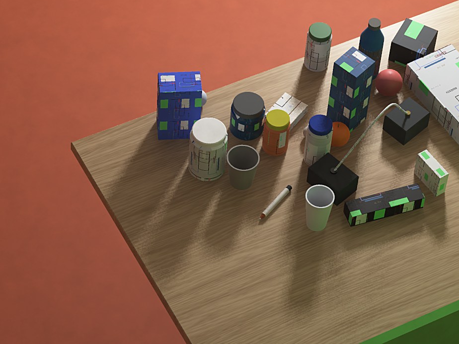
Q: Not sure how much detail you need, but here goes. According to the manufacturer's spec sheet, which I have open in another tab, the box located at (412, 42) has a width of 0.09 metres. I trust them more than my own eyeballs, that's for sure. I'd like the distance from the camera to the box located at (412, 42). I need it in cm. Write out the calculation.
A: Actual size = 9.0 cm (from the question)
Endpoints: (394, 37), (431, 52)
Size in pixels = √((431 - 394)² + (52 - 37)²) = 40 px
Focal length ≈ 1850 px
Distance from the camera = focal length · actual size / size in pixels = 1850 · 9.0 / 40 = 416.2 cm
